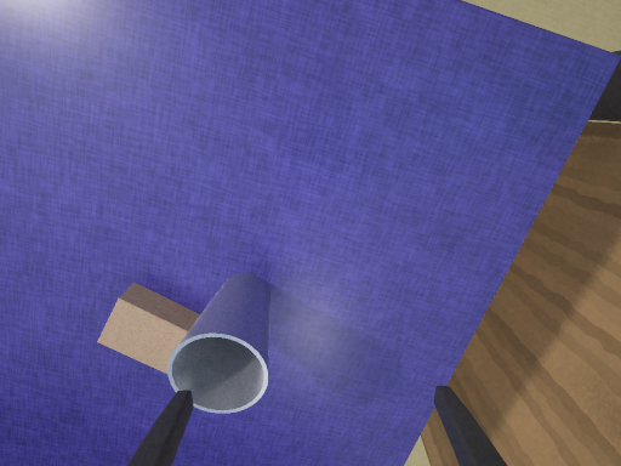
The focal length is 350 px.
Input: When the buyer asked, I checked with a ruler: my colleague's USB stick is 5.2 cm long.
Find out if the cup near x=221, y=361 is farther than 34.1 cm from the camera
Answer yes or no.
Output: No
